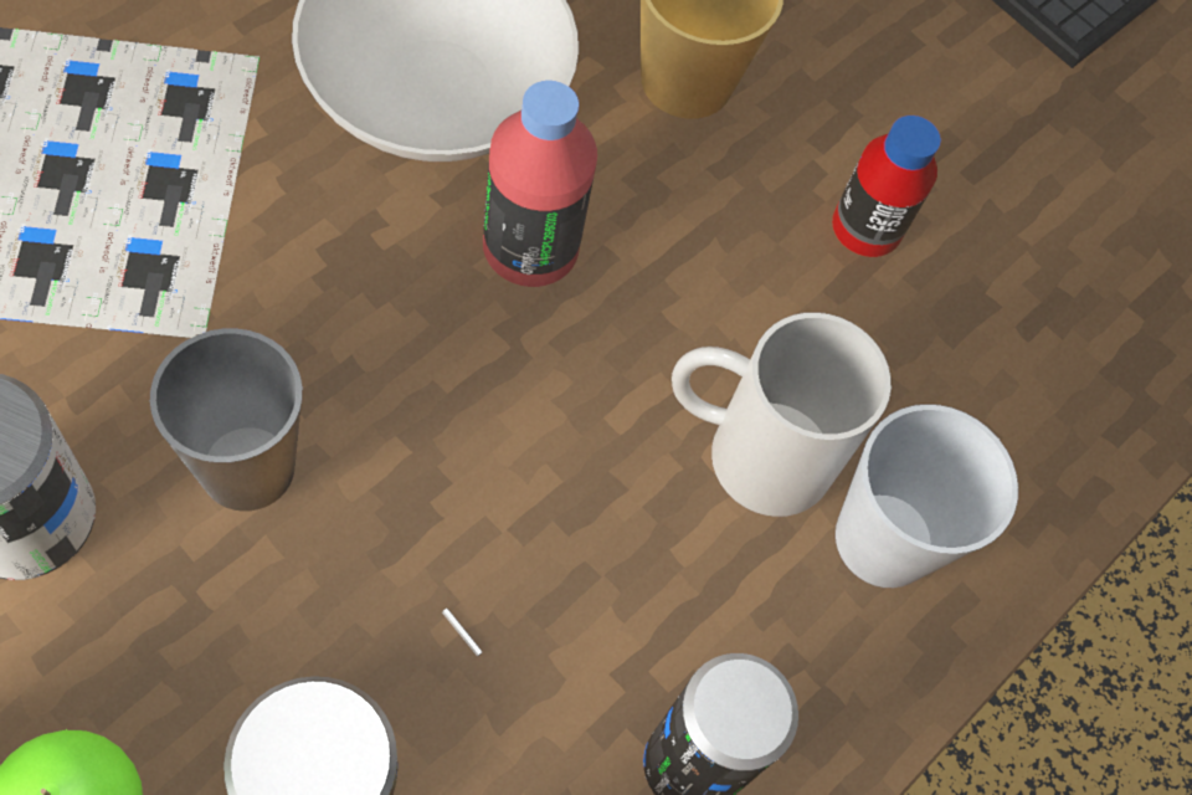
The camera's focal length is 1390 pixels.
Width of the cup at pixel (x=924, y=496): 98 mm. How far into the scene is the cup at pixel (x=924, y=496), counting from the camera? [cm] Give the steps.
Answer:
True size ≈ 9.8 cm (given)
Opposite edges: (836, 532), (1002, 446)
Size in pixels = √((1002 − 836)² + (532 − 446)²) = 187 px
Distance from the camera = focal length × true size ÷ size in pixels = 1390 × 9.8 ÷ 187 = 72.8 cm
